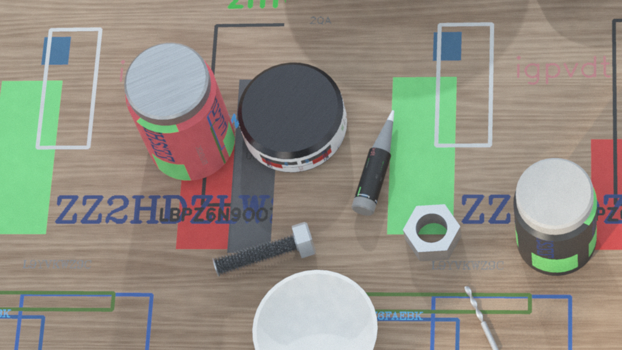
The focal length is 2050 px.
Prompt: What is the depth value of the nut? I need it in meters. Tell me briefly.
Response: 1.6 m from the camera.

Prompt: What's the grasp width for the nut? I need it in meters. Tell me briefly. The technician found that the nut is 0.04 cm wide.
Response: Roughly 0.04 m. The 0.04 cm figure must have the wrong number or unit.

